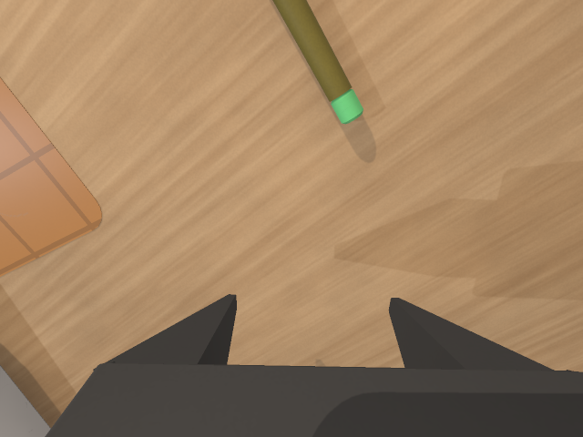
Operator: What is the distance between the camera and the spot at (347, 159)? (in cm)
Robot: 12
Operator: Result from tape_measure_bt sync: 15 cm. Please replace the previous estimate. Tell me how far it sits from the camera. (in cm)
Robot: 15
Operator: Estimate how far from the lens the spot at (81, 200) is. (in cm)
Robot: 16.2
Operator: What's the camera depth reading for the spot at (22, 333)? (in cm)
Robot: 20.3
